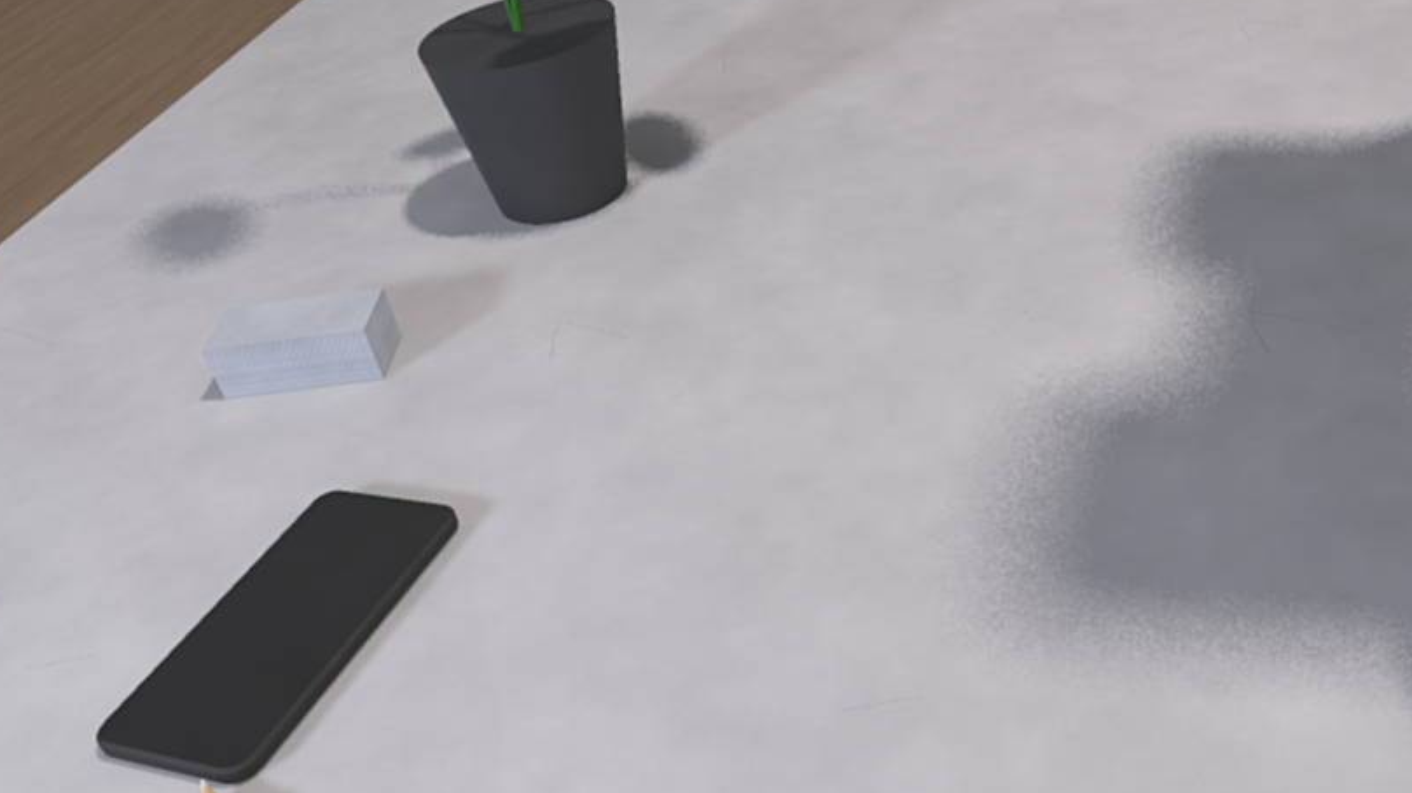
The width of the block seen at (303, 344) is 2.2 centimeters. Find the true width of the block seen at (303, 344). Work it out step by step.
Actual size = 2.2 cm (your figure)
So the width is 2.2 cm.
